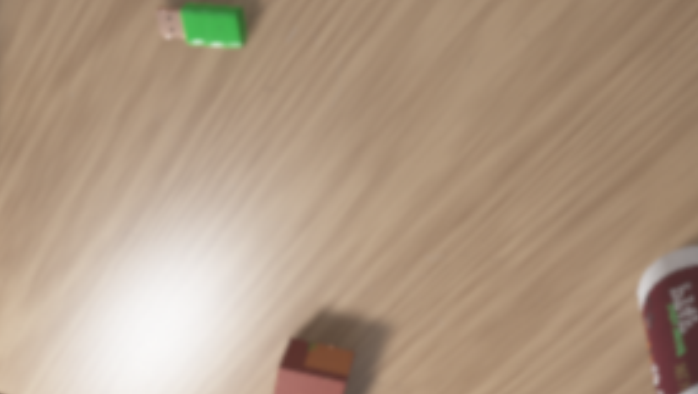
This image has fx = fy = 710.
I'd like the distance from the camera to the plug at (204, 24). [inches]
13

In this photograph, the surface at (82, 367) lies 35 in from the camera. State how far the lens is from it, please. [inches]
35

